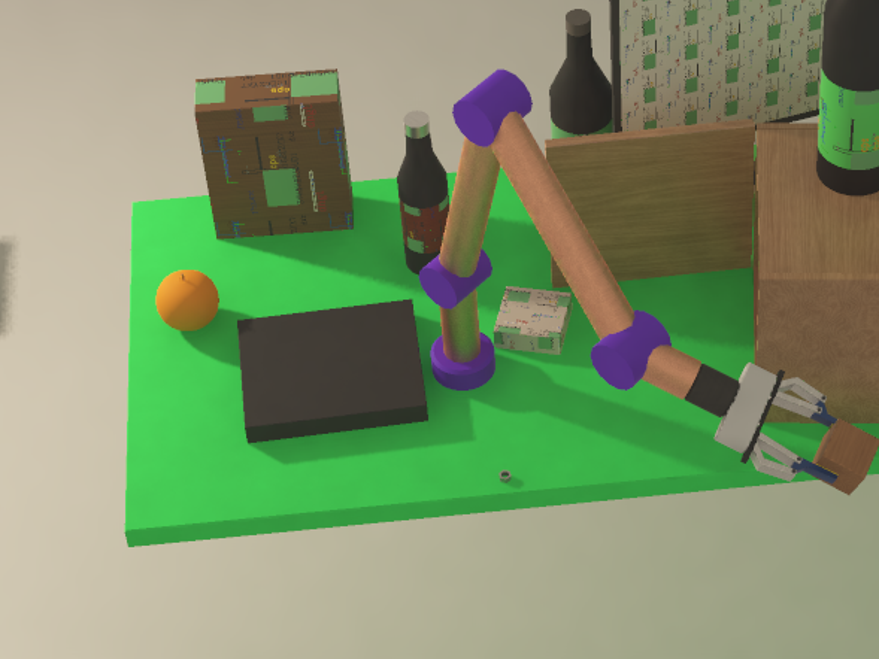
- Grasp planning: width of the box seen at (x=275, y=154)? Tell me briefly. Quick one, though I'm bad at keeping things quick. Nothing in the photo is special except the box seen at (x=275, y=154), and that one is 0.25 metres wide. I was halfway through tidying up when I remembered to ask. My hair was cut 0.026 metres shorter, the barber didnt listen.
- 0.25 metres wide.
